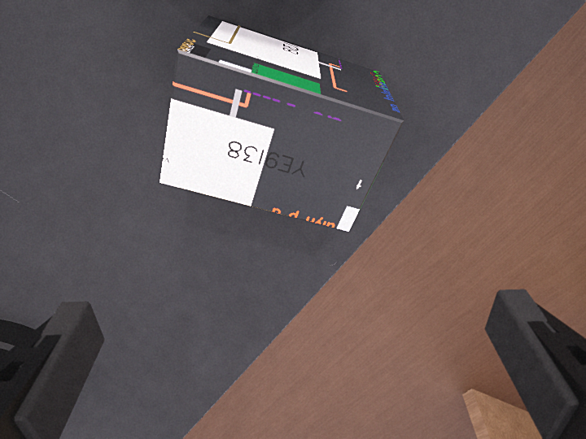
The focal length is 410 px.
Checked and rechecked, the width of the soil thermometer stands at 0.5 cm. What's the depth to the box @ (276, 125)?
The box @ (276, 125) sits about 14.6 cm away.
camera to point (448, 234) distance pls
Approximately 113.9 cm.
